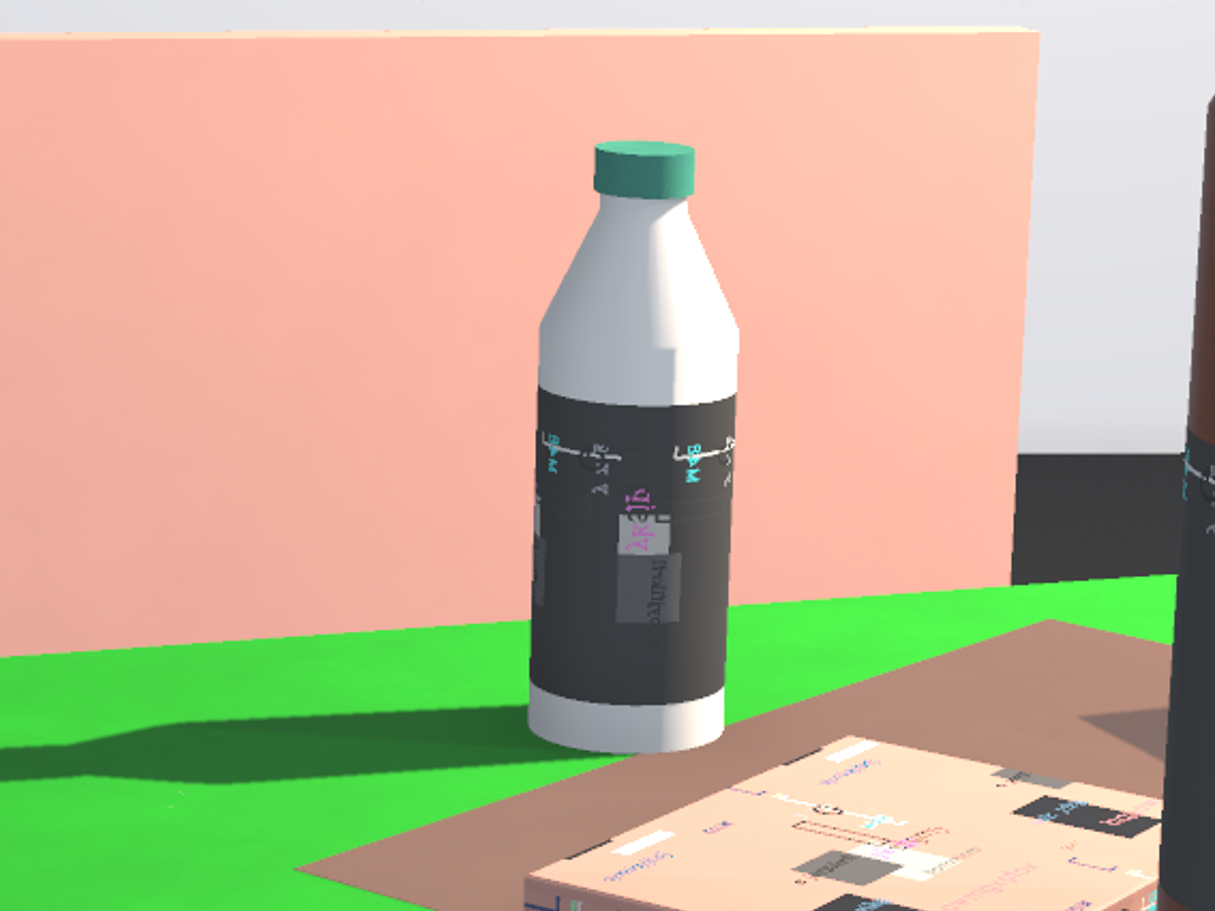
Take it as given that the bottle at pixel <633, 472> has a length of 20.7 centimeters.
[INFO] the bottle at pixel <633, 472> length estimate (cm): 20.7
